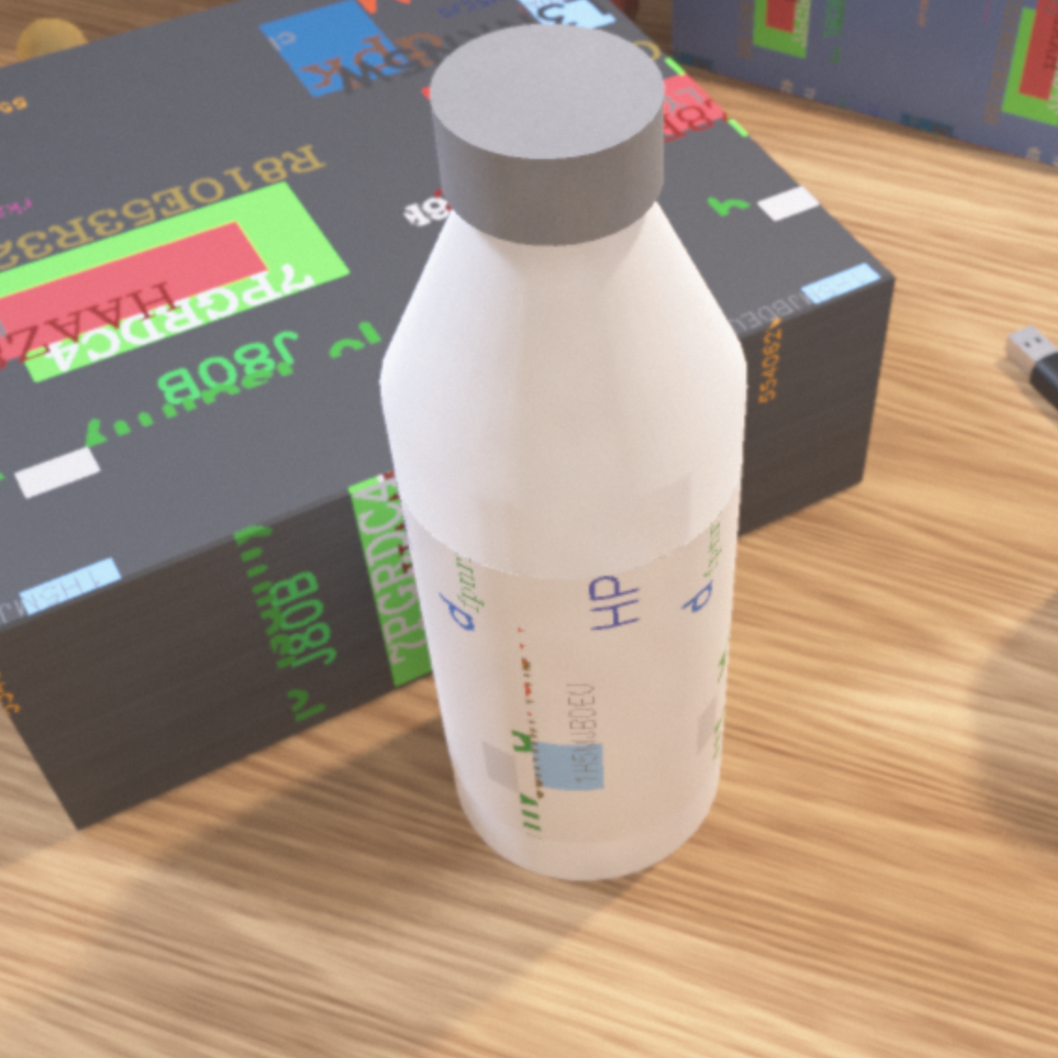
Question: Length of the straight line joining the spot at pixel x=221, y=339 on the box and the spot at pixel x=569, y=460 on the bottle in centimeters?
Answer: ~12.5 centimetres

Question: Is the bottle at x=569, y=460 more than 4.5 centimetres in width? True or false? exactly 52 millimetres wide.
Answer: true

